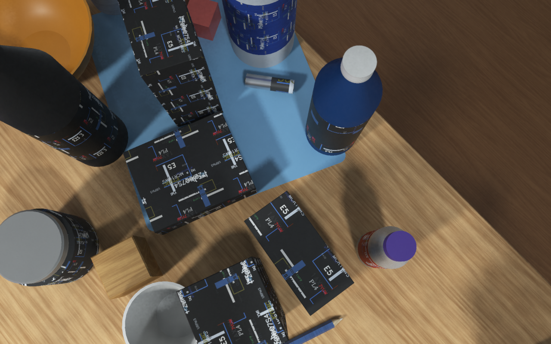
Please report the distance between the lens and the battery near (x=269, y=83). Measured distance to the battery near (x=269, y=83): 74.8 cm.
74.8 cm
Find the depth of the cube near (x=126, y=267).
Approximately 64.8 cm
